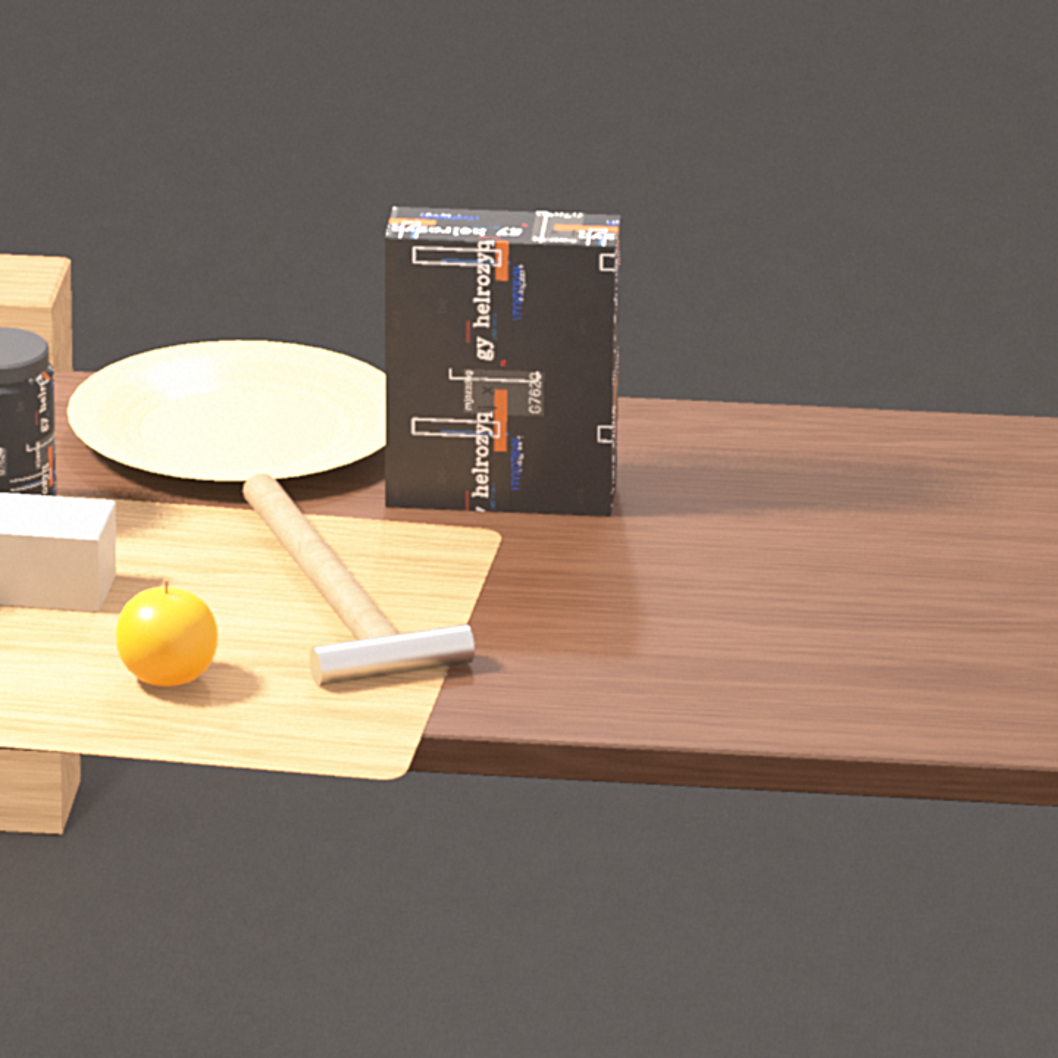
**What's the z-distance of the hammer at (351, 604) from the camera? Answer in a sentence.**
Seen from the camera, the hammer at (351, 604) lies at a depth of 16.3 ft.

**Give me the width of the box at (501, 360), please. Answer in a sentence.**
The width across the box at (501, 360) works out to 0.5 ft.

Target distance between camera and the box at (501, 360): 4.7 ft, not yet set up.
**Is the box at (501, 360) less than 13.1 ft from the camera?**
nope

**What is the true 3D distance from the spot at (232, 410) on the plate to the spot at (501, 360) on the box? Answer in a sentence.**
The 3D distance between the spot at (232, 410) on the plate and the spot at (501, 360) on the box comes to 0.9 ft.

